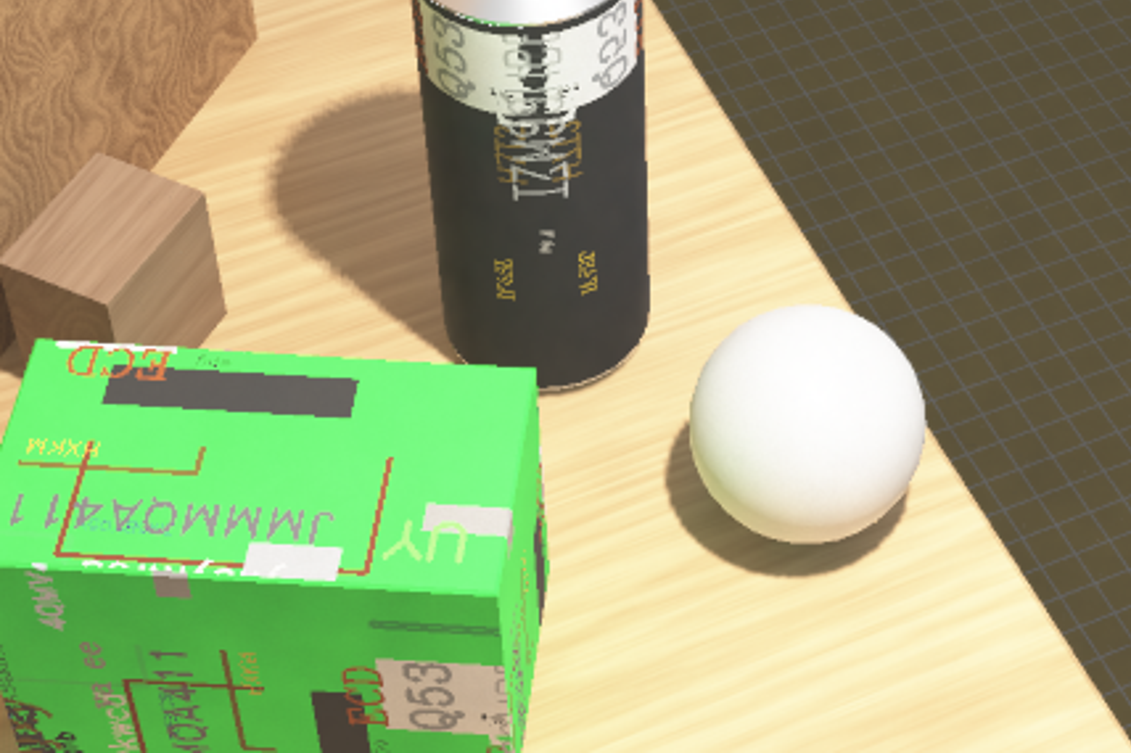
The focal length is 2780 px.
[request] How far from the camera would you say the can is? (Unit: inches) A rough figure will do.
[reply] Roughly 25 inches from the viewpoint.
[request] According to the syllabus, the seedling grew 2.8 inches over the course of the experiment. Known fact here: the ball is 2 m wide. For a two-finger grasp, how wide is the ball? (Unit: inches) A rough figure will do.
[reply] I think there's been a mix-up: it looks like 2 inches, not 2 m.
